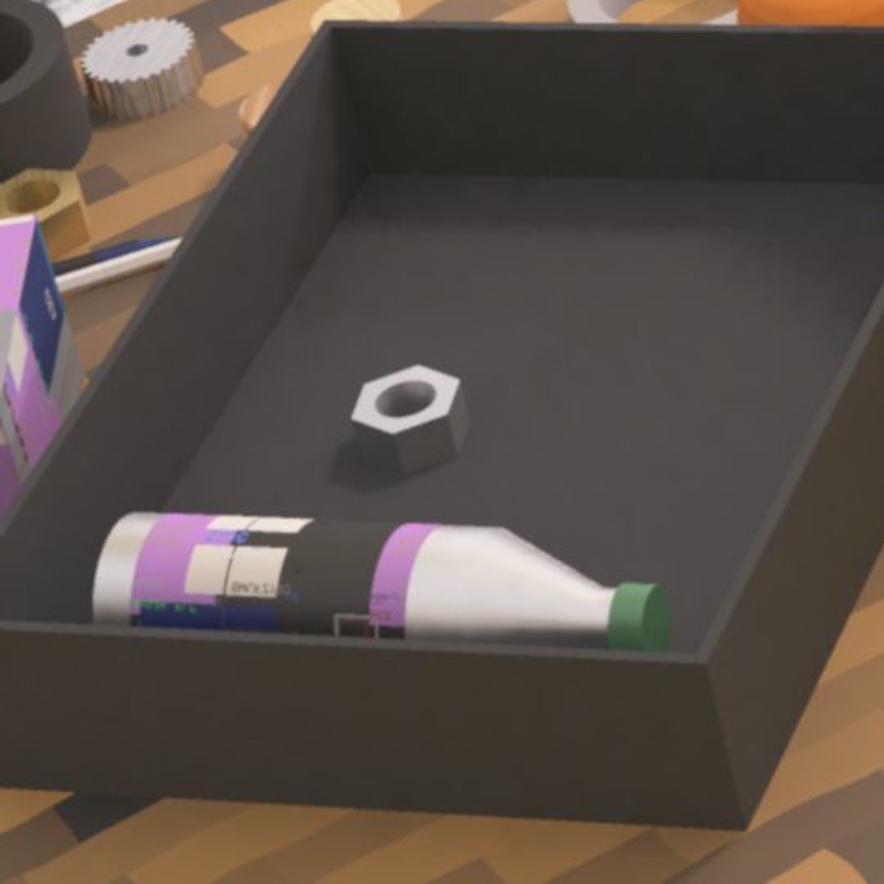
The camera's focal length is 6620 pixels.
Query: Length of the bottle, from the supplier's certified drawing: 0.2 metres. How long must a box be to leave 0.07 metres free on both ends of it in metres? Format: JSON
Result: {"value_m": 0.34}
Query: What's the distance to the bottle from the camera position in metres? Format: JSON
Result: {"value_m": 2.23}
